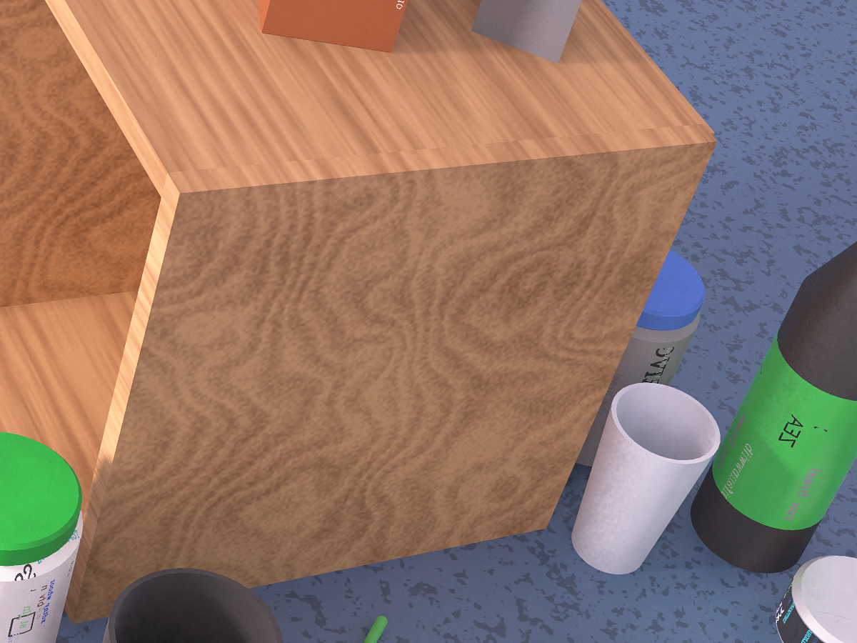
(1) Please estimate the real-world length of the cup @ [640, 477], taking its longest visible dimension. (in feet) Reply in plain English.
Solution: Looks like 0.4 feet.
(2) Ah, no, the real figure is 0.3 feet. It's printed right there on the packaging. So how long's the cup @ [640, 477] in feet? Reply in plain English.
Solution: 0.3 feet end to end.
